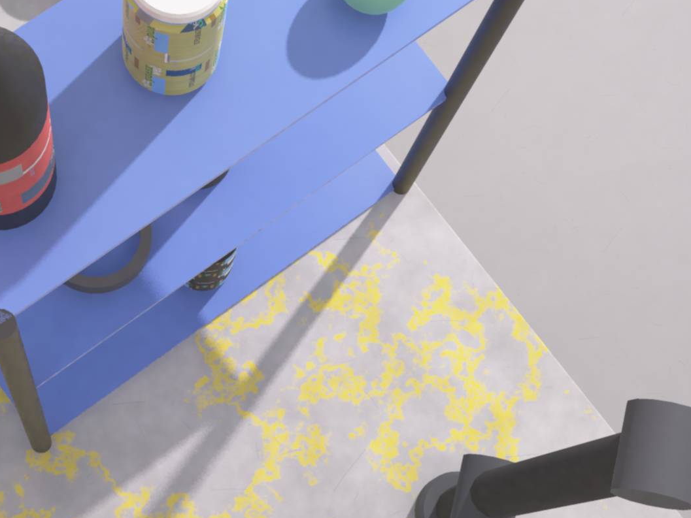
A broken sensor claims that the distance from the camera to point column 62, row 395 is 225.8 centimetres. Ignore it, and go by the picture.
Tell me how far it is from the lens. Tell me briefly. It's 171.3 centimetres away.
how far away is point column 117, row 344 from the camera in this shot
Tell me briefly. It's 173.3 centimetres away.
